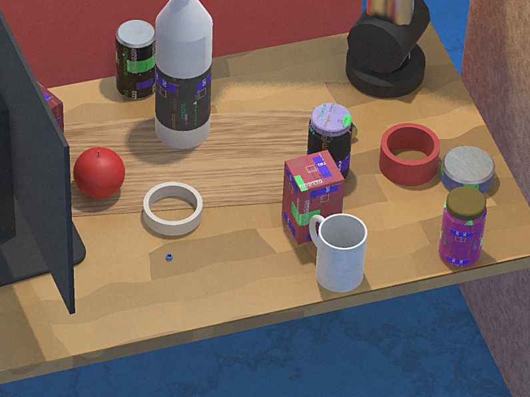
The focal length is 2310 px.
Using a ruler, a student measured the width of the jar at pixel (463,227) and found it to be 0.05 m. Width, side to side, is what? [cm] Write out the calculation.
True span ≈ 5.0 cm (your figure)
There's nothing to calculate: the width is 5.0 cm.
